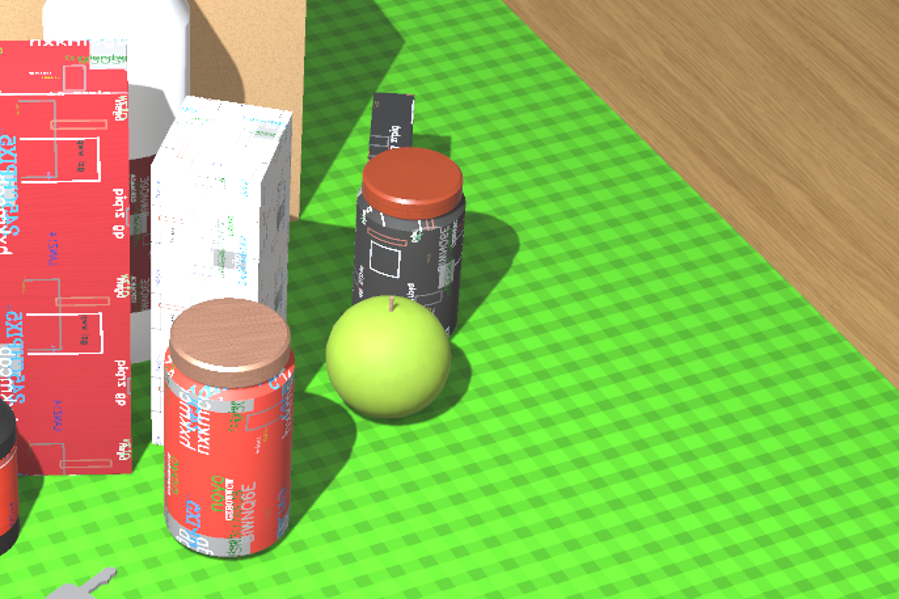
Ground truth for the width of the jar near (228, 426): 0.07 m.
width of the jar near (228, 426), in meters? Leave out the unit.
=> 0.07
